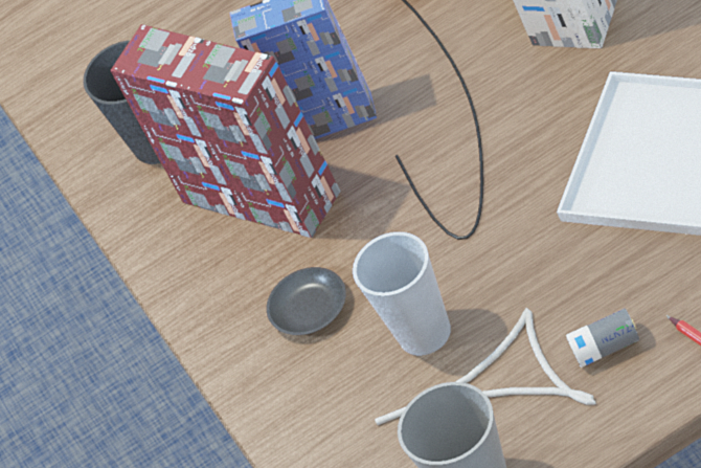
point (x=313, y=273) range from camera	420 centimeters
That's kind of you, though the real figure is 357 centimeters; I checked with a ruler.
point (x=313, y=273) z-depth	357 centimeters
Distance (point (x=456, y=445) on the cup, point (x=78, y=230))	120 centimeters
